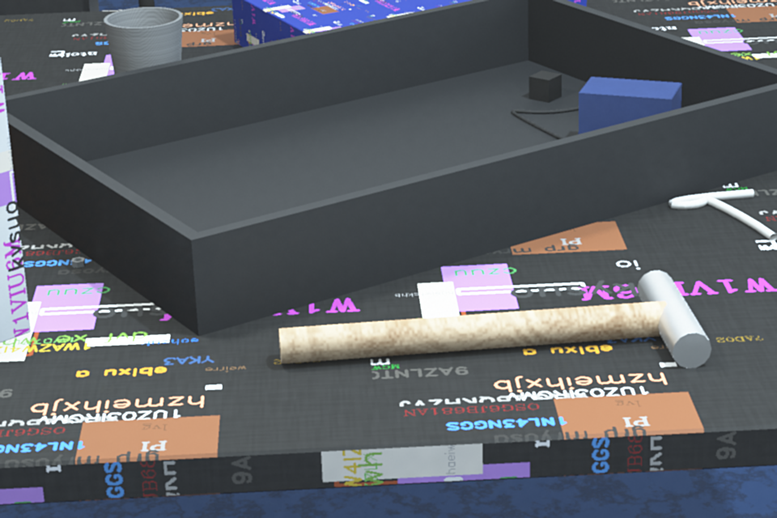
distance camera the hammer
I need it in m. 1.35
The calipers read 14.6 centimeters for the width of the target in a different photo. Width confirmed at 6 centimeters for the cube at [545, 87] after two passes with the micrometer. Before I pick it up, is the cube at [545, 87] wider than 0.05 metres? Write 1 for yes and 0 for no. 1
